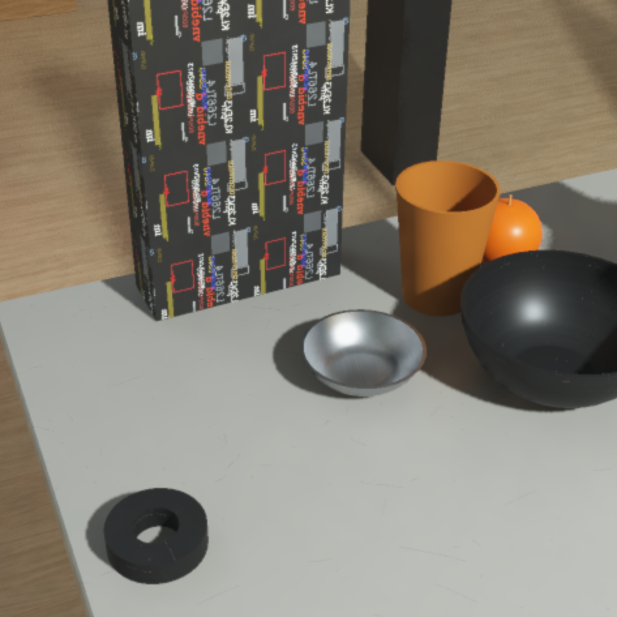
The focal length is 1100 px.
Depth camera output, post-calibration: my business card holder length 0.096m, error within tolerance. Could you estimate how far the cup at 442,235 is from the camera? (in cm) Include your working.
Physical size ≈ 7.5 cm
Opposite edges: (398, 226), (484, 249)
Size in the image = √((484 − 398)² + (249 − 226)²) = 89 px
Depth = focal length × physical size / size in the image = 1100 × 7.5 / 89 = 92.7 cm
